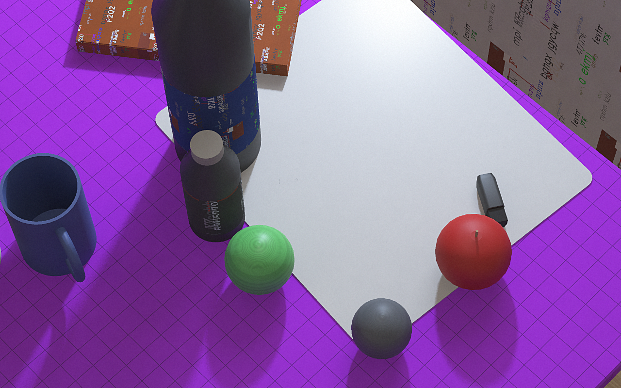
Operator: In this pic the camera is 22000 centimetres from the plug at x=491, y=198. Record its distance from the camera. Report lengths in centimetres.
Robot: I think there's been a mix-up: it looks like 153 centimetres, not 22000 centimetres.
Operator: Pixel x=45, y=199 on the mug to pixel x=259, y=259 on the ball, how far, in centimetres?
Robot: 23 centimetres
